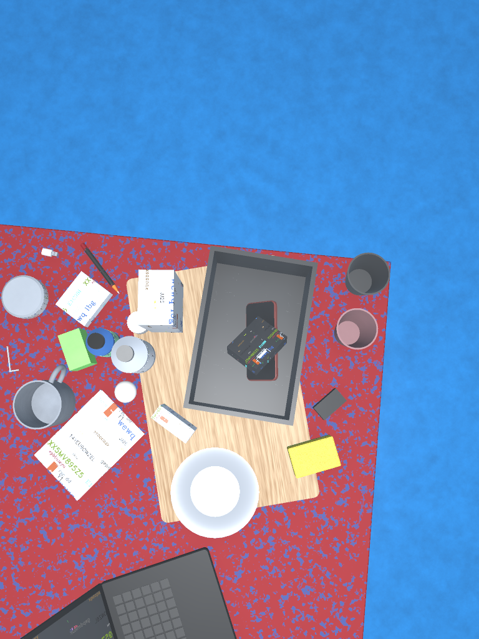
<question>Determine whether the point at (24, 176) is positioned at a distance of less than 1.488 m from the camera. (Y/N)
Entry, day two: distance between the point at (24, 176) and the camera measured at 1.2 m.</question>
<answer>Y</answer>
